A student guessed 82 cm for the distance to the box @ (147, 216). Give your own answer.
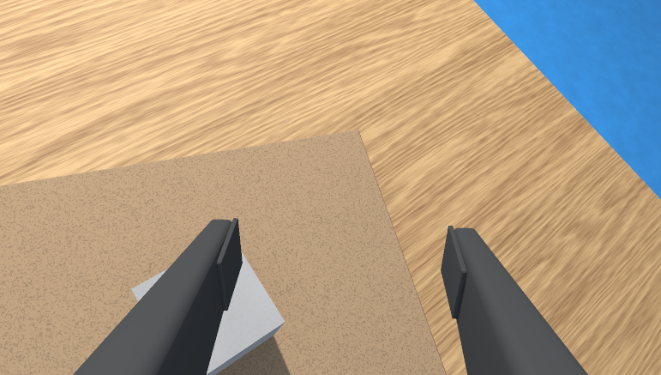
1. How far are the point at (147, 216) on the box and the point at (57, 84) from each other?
approx. 12.3 cm
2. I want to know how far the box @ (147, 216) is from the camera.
approx. 26.2 cm
